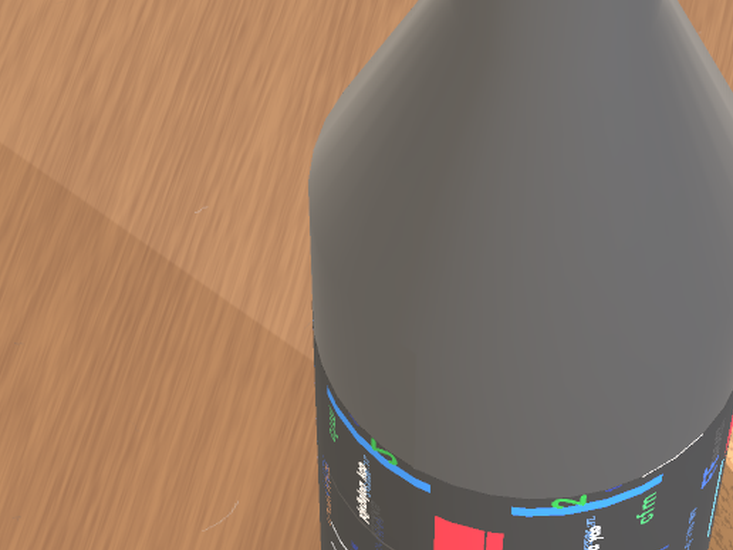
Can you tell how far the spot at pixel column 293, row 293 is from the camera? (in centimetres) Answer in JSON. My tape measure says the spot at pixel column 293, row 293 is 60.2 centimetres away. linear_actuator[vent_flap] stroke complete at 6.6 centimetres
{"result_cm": 60.2}
